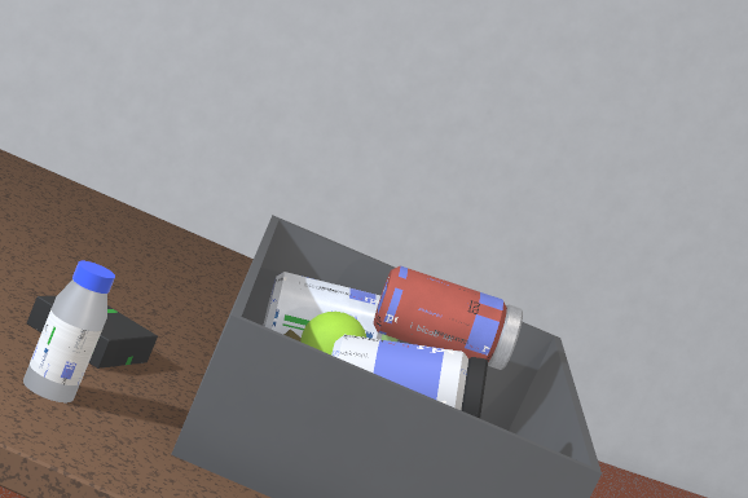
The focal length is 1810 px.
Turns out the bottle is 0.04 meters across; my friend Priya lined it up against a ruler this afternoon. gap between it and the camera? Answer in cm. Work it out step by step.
True size = 4.0 cm (as stated)
Endpoints: (47, 321), (96, 341)
Apparent size = √((96 − 47)² + (341 − 321)²) = 53 px
Depth = focal length × true size / apparent size = 1810 × 4.0 / 53 = 136.6 cm
